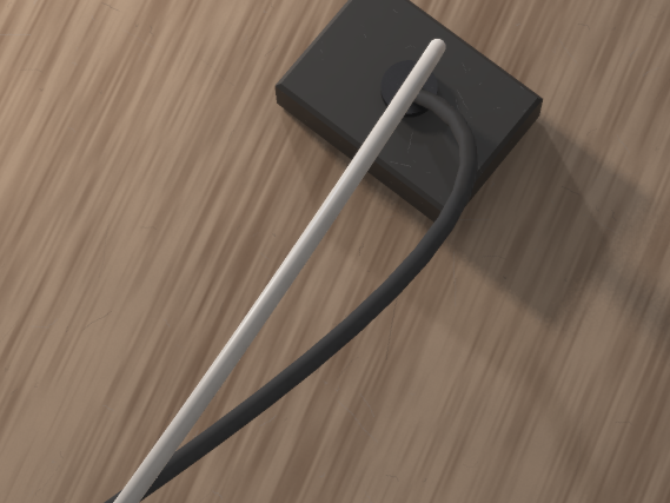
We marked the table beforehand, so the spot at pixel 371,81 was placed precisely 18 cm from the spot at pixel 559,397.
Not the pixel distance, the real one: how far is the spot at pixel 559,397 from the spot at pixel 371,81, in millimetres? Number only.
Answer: 180
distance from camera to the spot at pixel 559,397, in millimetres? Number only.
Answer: 1064
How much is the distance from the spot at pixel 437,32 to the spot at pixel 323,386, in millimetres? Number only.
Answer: 184
